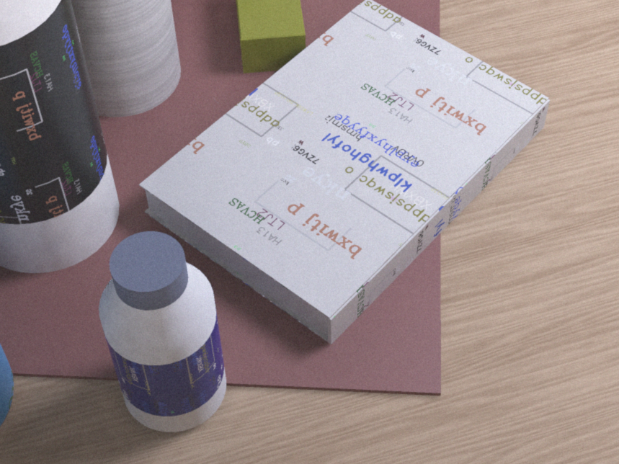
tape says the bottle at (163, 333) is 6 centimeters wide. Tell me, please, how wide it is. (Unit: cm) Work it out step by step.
Real size = 6.0 cm (as stated)
There's nothing to calculate: the width is 6.0 cm.
